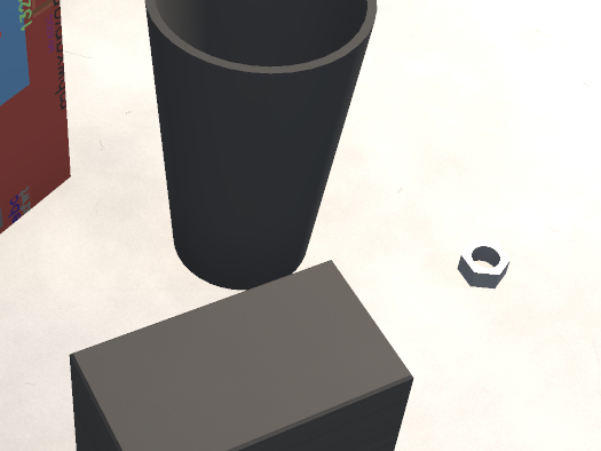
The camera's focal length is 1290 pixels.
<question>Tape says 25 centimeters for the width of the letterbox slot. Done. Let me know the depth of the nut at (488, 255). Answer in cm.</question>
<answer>48.4 centimeters</answer>
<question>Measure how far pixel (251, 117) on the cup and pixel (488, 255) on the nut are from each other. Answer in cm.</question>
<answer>13.4 centimeters</answer>
